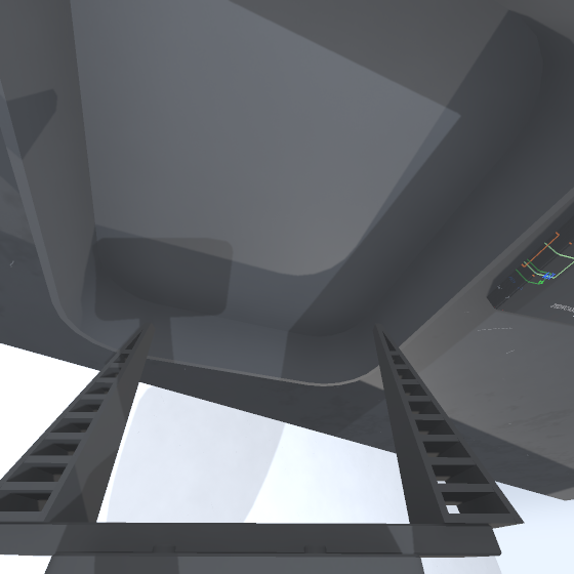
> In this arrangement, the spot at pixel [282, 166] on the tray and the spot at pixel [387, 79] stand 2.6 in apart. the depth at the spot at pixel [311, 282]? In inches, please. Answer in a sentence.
The camera is 9 in from the spot at pixel [311, 282].
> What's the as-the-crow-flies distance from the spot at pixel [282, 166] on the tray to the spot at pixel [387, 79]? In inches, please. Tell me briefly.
According to the information above, 2.6 in.
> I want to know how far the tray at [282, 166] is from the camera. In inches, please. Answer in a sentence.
The depth is 6.5 in.
